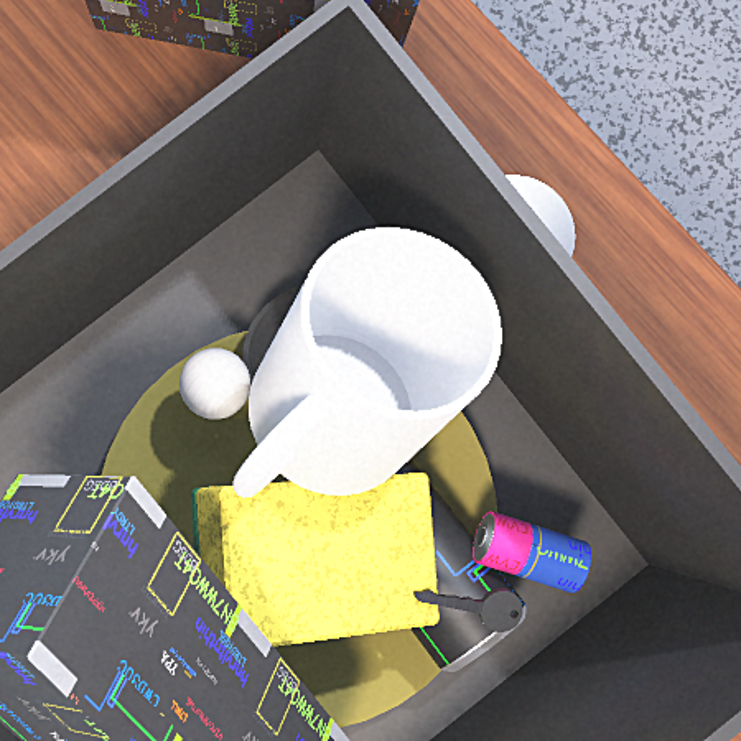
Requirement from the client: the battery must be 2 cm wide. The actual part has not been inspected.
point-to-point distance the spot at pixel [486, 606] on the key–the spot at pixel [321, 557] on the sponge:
8.3 cm
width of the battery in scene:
2.4 cm
